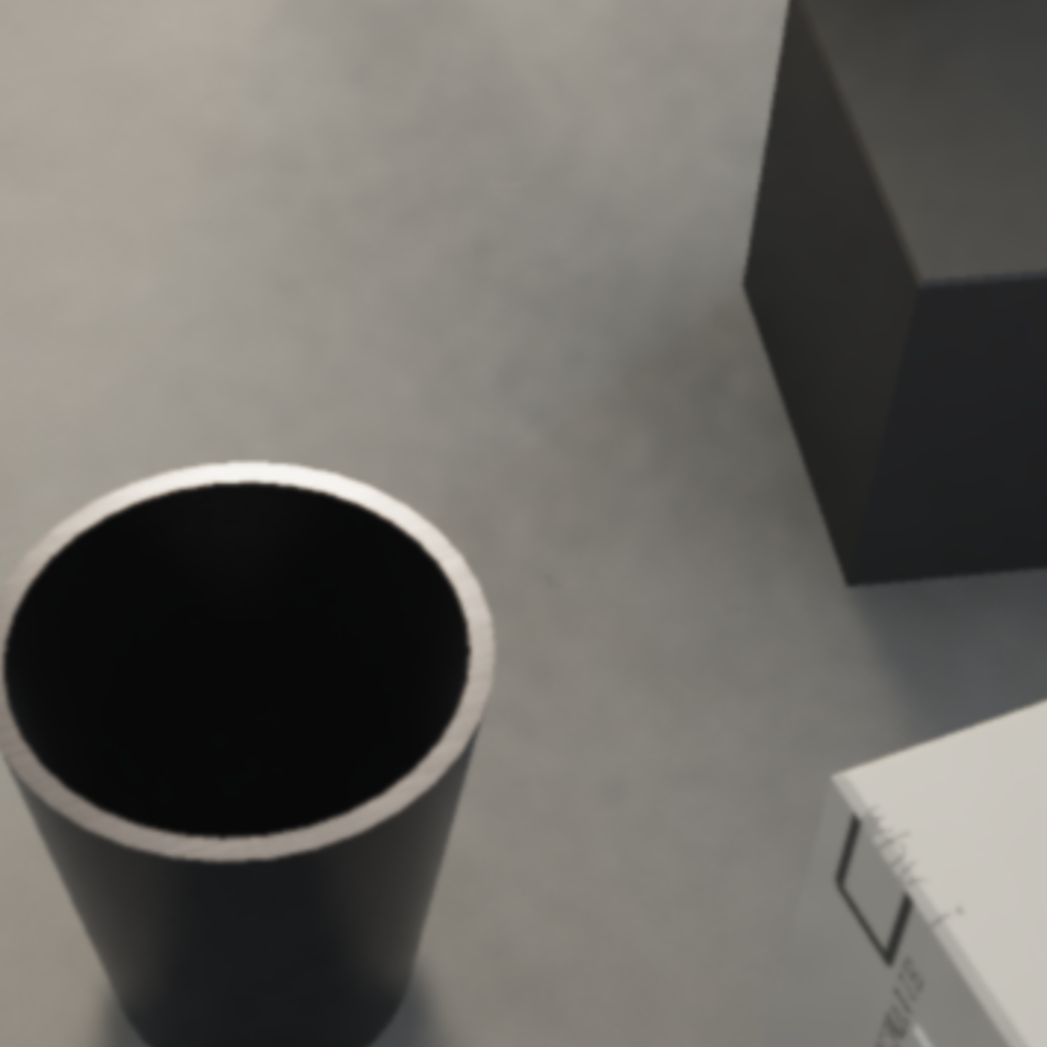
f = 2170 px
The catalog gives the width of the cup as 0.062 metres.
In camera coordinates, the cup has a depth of 0.334 metres.
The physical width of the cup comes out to 0.062 metres.
